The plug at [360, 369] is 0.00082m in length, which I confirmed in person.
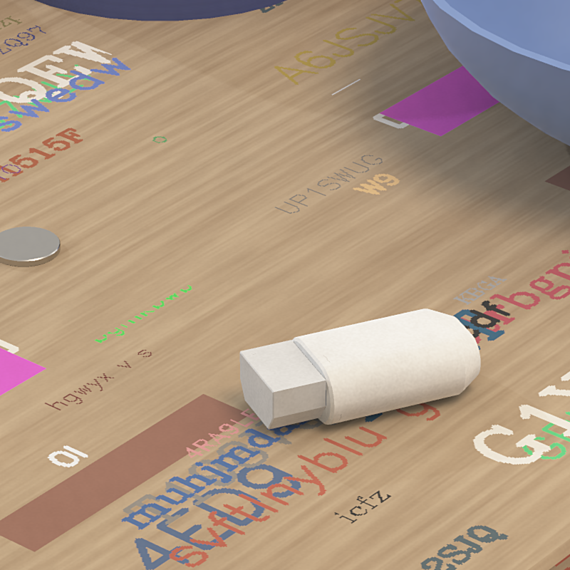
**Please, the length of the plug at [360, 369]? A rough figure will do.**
That 0.00082m doesn't fit this picture. I'd estimate 0.06m.

